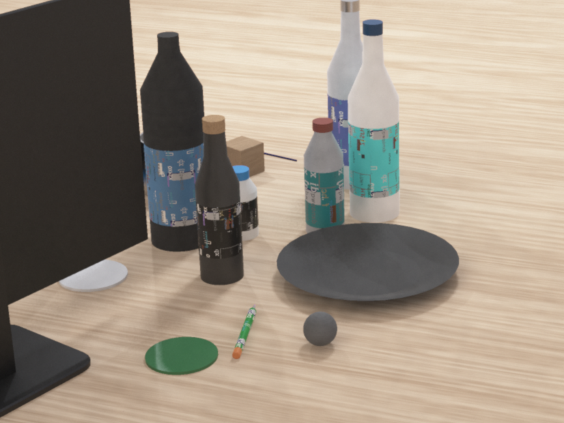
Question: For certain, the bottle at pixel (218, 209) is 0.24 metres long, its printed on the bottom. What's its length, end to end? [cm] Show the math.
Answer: True size = 24.0 cm (as stated)
So the length is 24.0 cm.
